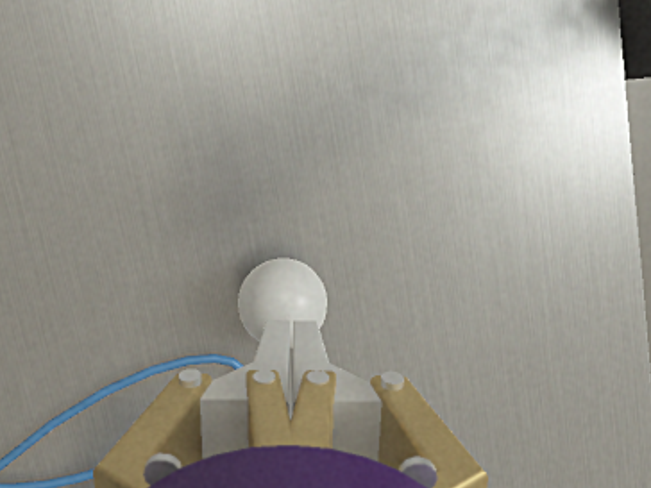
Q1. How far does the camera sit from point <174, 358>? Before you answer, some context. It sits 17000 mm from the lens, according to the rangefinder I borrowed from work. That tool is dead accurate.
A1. That 17000 mm doesn't fit this picture. I'd estimate 281 mm.

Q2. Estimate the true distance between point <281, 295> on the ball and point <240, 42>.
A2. Close to 115 mm.

